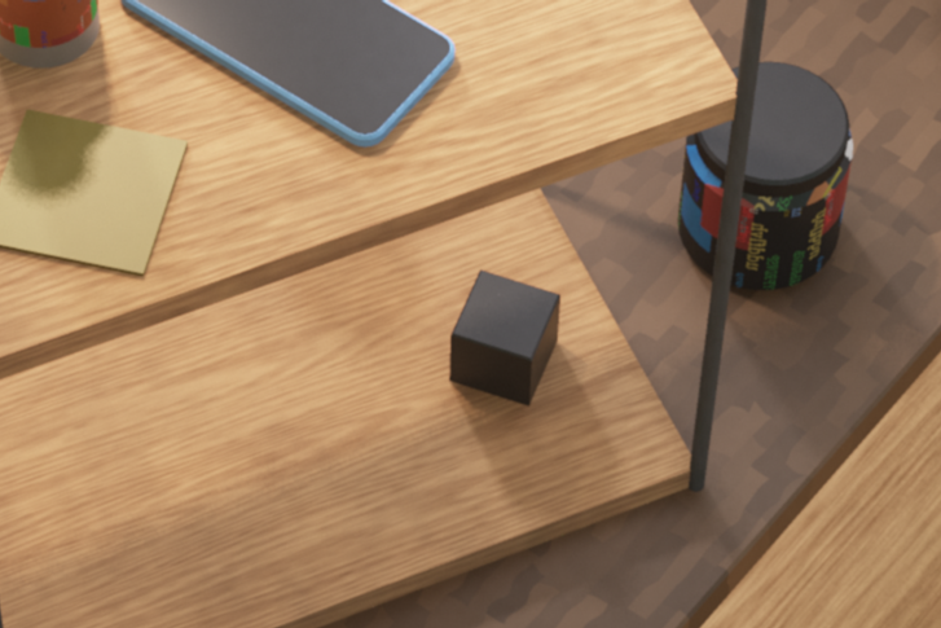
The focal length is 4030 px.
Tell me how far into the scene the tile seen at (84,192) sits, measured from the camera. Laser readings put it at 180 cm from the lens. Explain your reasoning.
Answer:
Depth = 180.0 cm (given)
So the depth is 180.0 cm.
